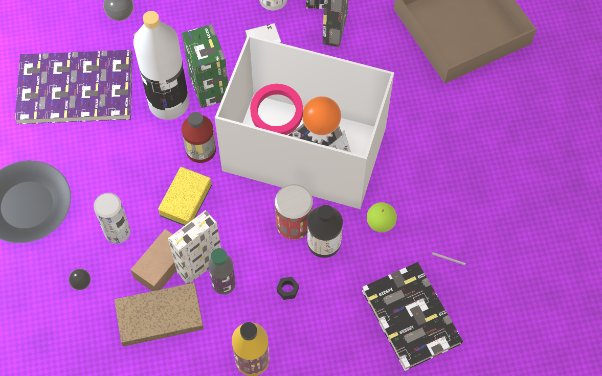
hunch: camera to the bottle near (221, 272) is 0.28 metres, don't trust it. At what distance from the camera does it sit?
1.97 metres

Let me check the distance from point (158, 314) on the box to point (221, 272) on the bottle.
0.16 metres

